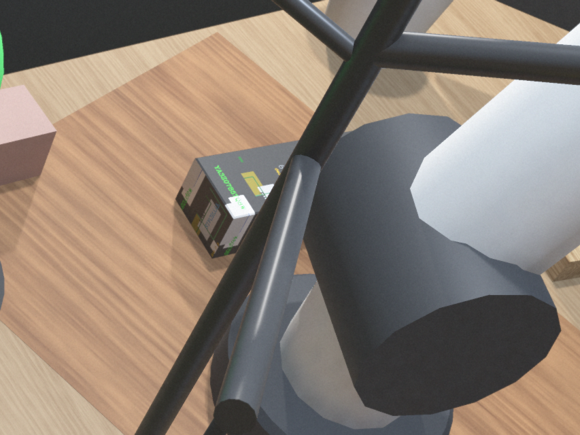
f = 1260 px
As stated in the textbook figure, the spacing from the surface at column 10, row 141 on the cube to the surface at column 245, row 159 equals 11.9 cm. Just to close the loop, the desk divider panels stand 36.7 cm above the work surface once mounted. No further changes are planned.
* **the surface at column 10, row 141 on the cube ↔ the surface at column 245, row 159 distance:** 11.9 cm.
